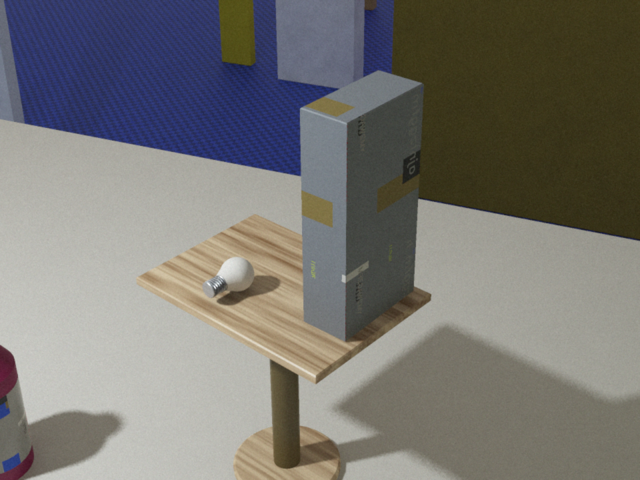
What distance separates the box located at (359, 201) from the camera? 27 inches
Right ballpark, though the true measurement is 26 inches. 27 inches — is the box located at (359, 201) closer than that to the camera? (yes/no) yes
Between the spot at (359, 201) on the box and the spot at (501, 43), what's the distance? 70 inches
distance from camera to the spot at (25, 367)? 39 inches
